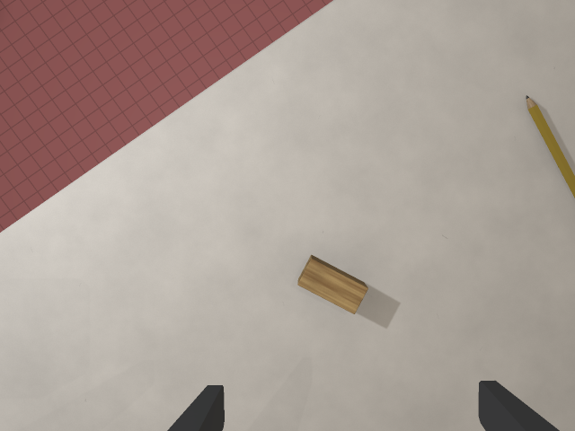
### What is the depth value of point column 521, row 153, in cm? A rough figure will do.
Somewhere near 37 centimetres.

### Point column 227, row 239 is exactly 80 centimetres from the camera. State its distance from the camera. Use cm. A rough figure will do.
Using the given value, 80 centimetres.

